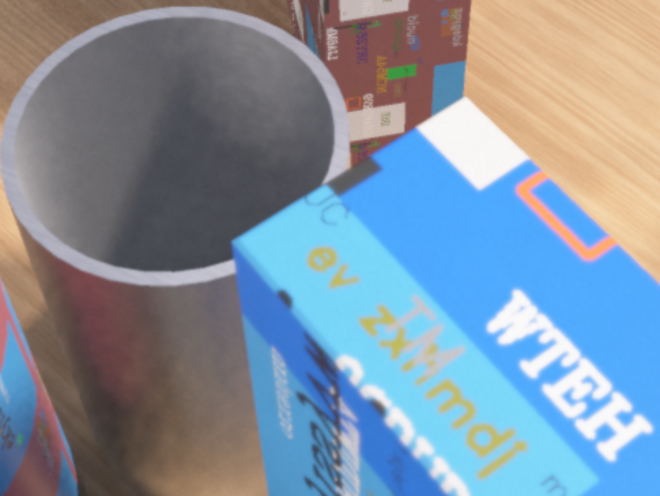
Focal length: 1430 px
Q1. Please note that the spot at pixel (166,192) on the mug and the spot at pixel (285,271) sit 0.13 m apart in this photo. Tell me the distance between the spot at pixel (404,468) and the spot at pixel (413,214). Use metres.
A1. 0.025

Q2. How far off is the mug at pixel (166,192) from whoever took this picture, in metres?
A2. 0.264

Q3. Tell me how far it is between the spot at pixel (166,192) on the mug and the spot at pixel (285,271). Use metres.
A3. 0.13

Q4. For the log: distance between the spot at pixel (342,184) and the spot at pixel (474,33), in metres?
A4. 0.196

